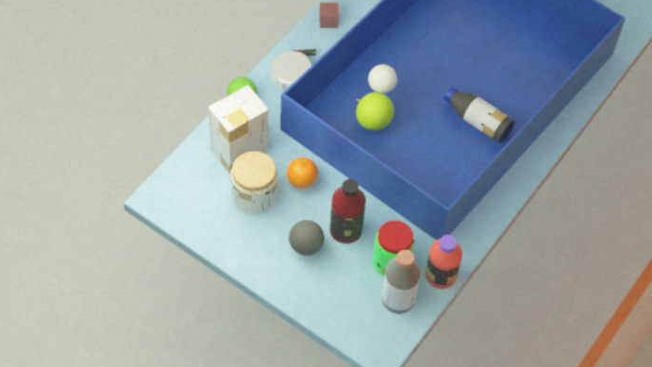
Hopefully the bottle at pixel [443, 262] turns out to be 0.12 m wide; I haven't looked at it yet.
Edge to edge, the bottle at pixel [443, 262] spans 0.06 m.
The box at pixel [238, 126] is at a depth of 2.54 m.
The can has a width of 0.09 m.
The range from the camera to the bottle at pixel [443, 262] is 2.44 m.
